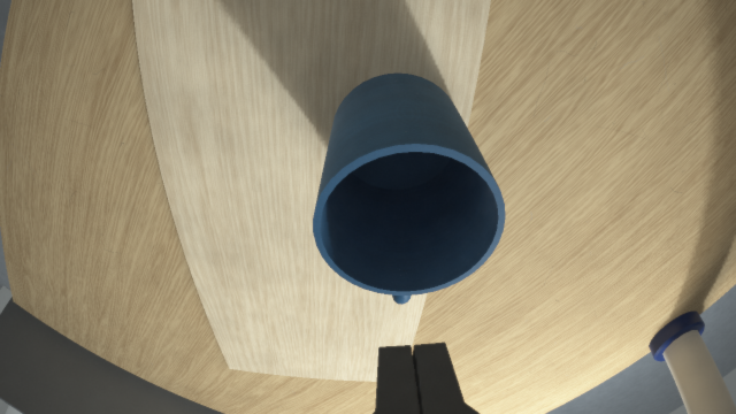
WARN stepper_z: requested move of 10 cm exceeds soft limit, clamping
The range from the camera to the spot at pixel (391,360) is 10 cm.
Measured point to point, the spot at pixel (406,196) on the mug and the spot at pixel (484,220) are 7.5 cm apart.
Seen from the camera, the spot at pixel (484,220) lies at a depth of 16.2 cm.
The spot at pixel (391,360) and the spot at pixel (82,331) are 49.8 cm apart.
